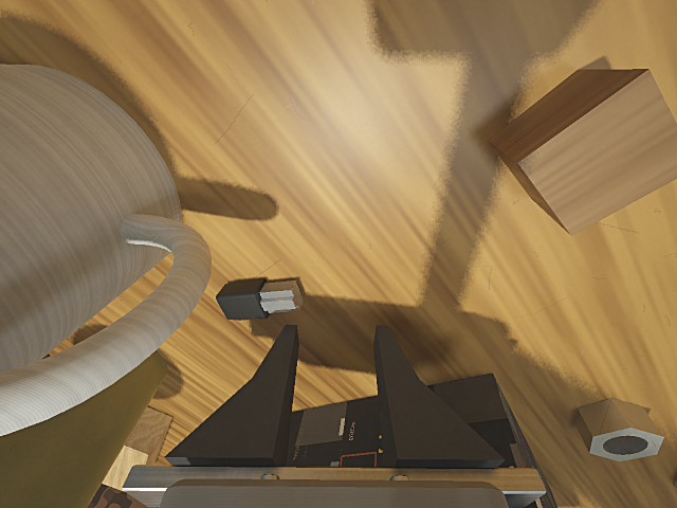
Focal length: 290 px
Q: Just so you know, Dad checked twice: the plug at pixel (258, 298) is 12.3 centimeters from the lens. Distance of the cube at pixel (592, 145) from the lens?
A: Approximately 6.3 centimeters.
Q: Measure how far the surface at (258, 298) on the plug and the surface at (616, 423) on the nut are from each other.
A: Approximately 16.9 centimeters.
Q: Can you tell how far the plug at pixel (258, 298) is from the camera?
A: 12.3 centimeters.
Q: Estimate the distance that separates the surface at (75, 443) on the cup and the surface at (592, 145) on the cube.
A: Approximately 21.1 centimeters.
